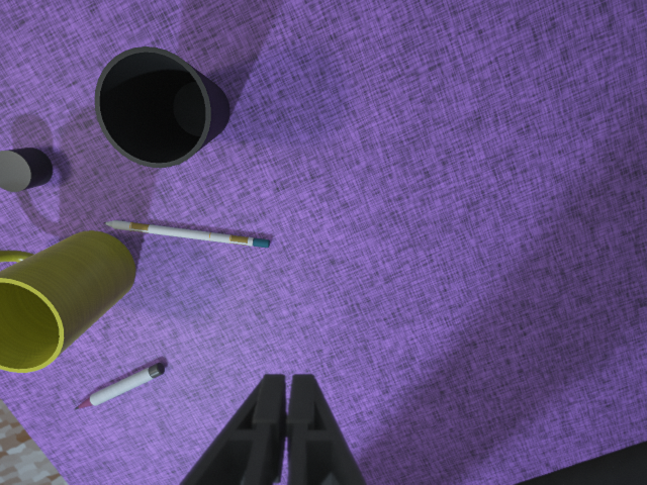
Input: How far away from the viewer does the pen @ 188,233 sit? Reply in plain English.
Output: The z-distance from the camera to the pen @ 188,233 is 381 millimeters.
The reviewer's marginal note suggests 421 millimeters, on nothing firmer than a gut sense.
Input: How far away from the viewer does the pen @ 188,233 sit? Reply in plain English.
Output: The distance between the lens and the pen @ 188,233 is 381 millimeters.
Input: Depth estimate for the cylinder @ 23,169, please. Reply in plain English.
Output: The cylinder @ 23,169 is at a depth of 344 millimeters.
